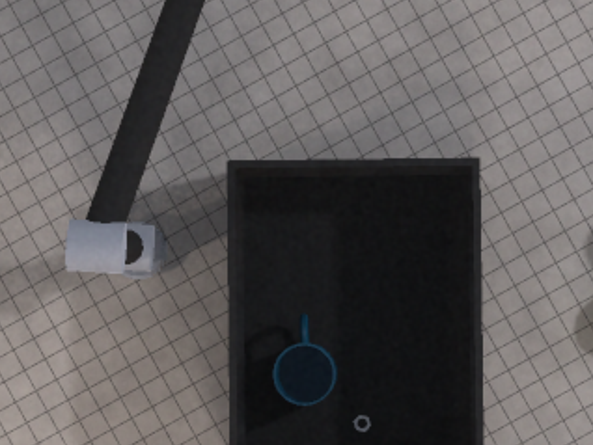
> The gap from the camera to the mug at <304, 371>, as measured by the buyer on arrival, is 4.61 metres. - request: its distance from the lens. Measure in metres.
From what you told me, 4.61 metres.
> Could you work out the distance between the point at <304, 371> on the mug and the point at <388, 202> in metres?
I get 0.28 metres.
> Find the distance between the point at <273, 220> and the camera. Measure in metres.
It's 4.62 metres away.
